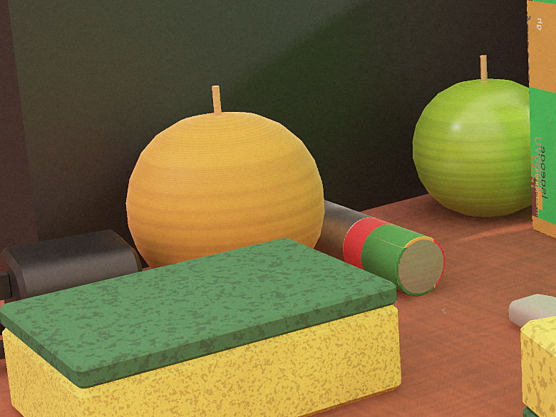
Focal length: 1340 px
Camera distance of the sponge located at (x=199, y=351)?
34.7 centimetres.
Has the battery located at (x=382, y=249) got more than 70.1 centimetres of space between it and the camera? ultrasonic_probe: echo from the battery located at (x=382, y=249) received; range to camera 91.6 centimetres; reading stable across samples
Yes.
